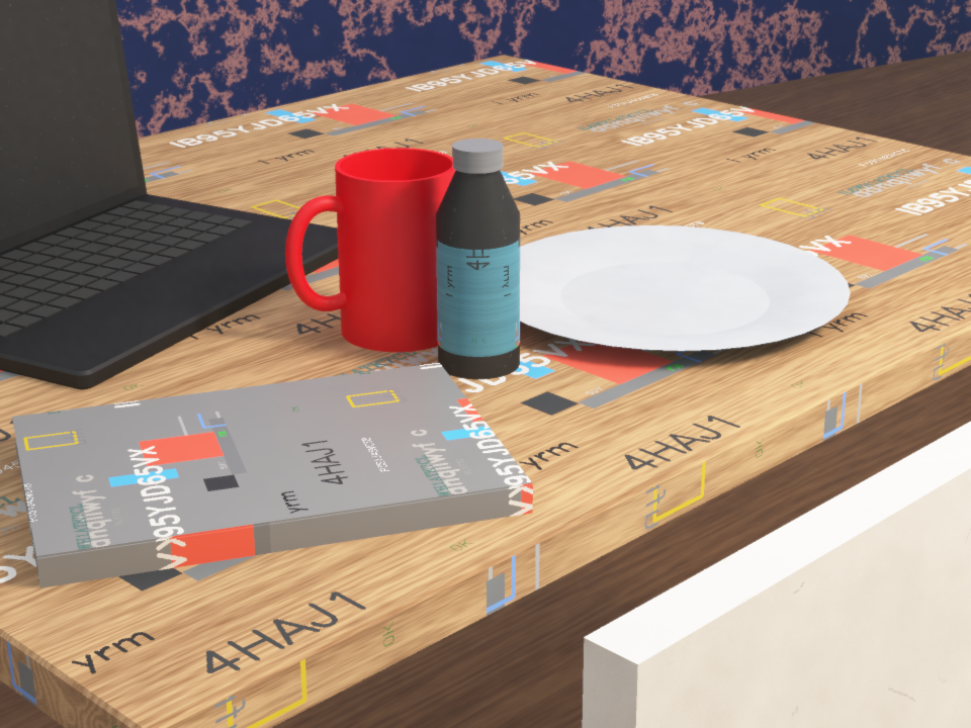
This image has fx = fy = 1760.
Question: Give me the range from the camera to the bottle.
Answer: About 1.043 m

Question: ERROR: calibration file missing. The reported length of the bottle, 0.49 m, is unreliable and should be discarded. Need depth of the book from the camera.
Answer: About 0.916 m

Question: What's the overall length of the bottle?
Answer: About 0.145 m

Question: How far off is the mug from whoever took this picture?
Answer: About 1.086 m

